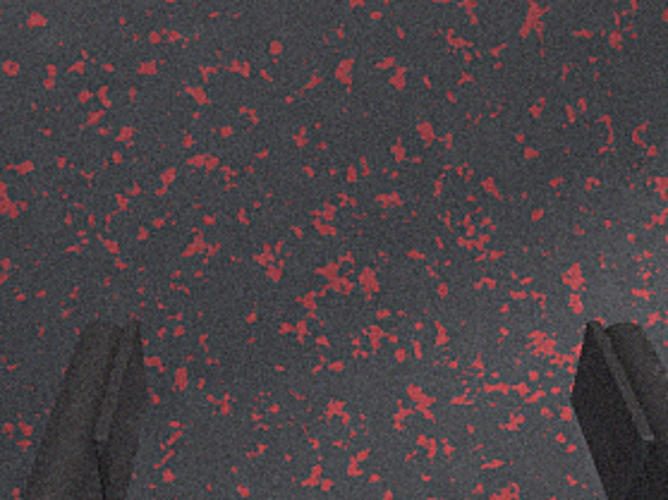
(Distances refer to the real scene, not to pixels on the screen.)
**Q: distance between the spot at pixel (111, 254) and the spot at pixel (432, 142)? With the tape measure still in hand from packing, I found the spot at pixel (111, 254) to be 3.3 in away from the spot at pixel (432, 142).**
3.3 in

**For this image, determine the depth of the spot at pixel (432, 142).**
7.7 in

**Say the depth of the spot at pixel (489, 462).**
9.1 in

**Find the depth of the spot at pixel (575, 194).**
8 in

